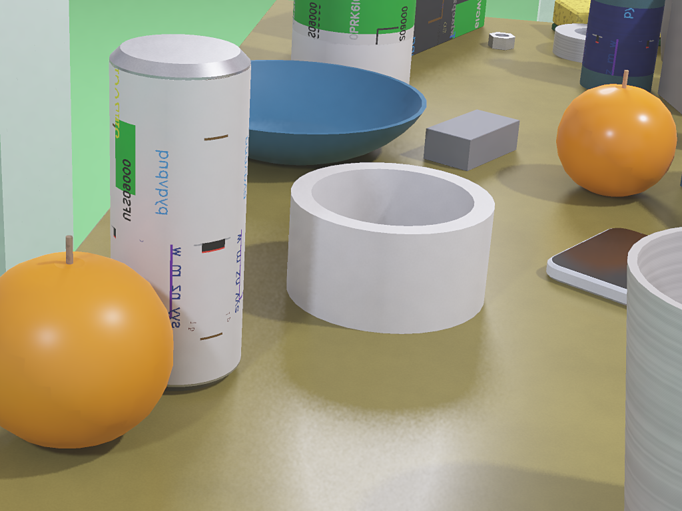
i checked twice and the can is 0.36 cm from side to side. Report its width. About 5.2 cm, going by the photo. Is 0.36 cm a typo?
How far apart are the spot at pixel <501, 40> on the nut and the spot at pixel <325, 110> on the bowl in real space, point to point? 27.8 cm
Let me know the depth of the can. 48.5 cm
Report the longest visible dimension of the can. 13.9 cm
